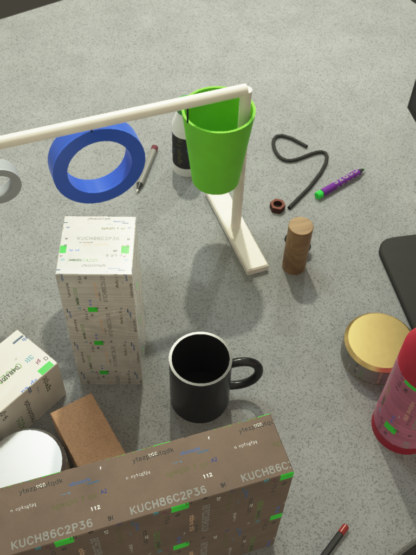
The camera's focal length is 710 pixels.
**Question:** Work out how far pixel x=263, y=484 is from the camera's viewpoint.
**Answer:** 58.1 centimeters.

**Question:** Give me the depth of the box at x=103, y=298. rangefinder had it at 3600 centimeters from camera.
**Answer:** 3600 centimeters can't be right. It looks like about 70.1 centimeters.

